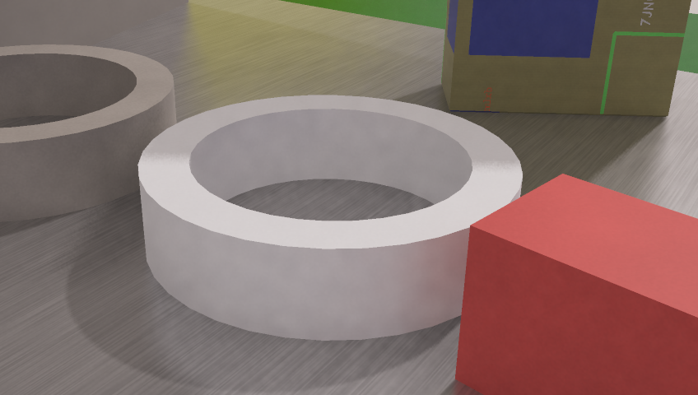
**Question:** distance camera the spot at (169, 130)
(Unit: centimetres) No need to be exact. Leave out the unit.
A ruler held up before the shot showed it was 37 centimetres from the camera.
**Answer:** 37

